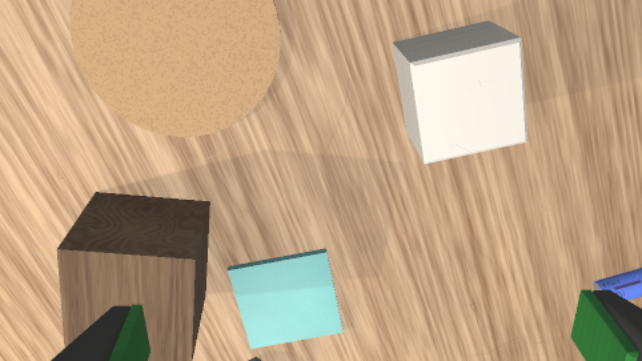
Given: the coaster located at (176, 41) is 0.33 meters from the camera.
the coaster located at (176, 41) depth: 0.33 meters
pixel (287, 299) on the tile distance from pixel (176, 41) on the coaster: 0.18 meters
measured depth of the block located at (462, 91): 0.3 meters
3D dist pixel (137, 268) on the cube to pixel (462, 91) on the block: 0.19 meters
